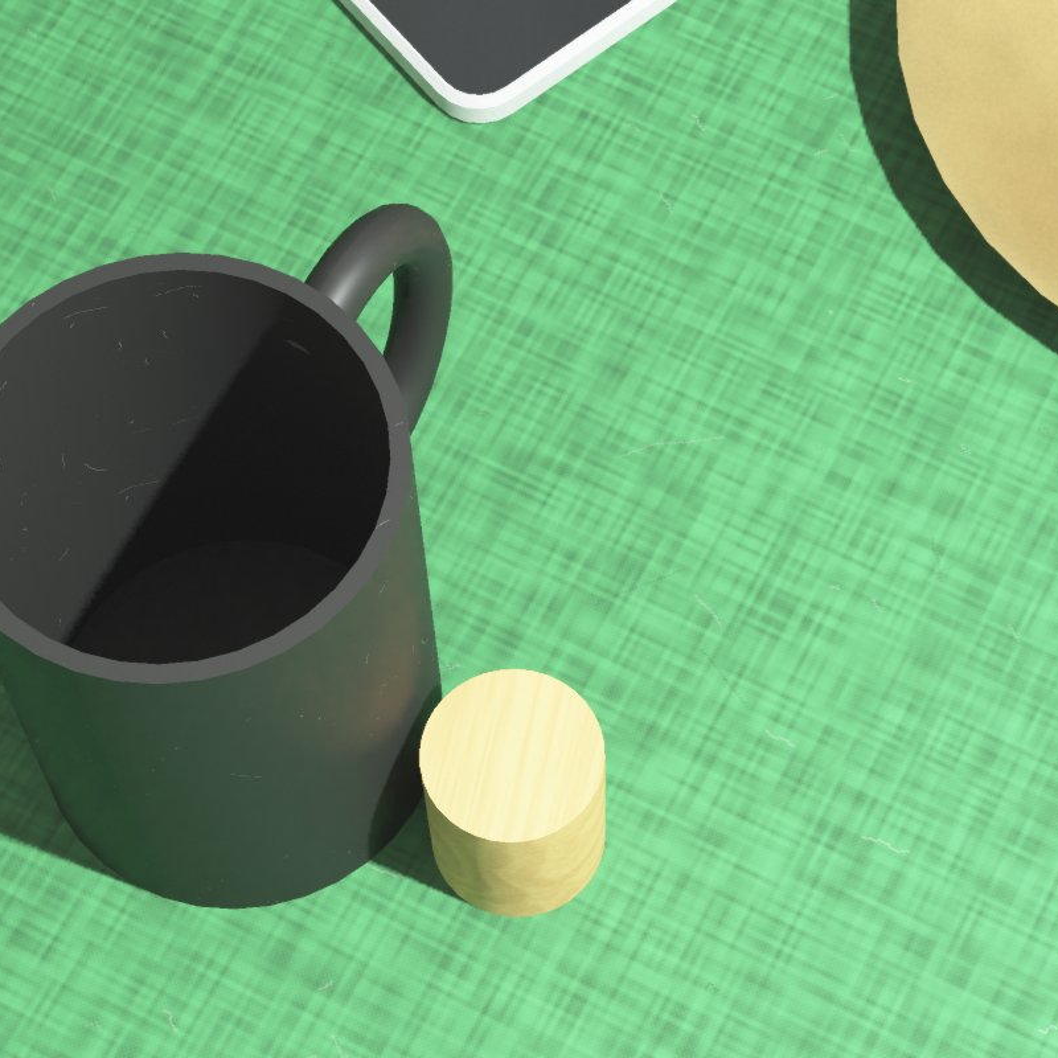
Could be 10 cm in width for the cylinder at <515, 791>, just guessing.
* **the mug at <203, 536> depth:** 56 cm.
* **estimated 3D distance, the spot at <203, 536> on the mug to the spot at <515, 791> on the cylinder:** 9 cm.
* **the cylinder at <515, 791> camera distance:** 50 cm.
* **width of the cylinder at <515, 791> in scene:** 3 cm.
